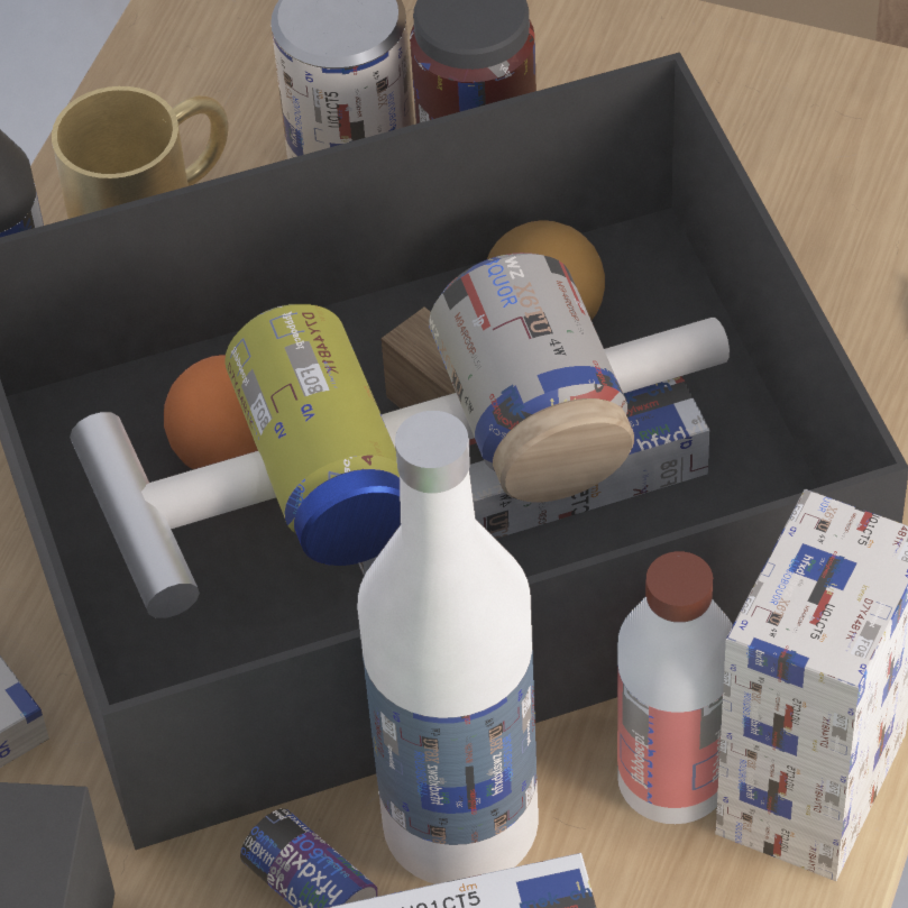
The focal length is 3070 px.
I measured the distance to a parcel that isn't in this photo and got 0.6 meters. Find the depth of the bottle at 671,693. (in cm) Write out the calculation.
Real size ≈ 4.9 cm
Endpoints: (618, 682), (722, 691)
Size in pixels = √((722 − 618)² + (691 − 682)²) = 104 px
Depth = focal length × real size ÷ size in pixels = 3070 × 4.9 ÷ 104 = 144.6 cm
